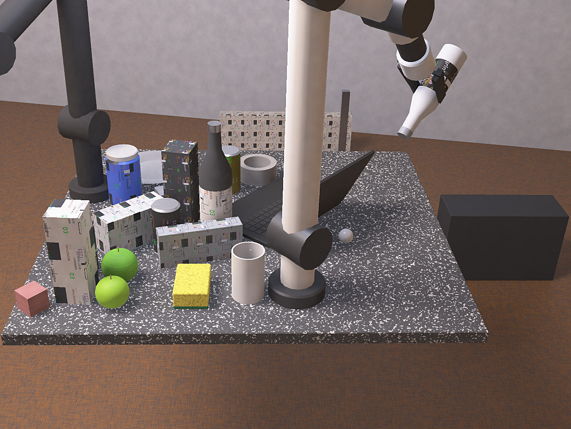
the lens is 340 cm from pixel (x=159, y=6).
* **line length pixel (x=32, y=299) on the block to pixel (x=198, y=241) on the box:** 30 cm
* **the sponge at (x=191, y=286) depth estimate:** 122 cm
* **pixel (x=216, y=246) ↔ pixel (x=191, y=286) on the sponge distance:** 14 cm
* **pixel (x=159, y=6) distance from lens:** 340 cm
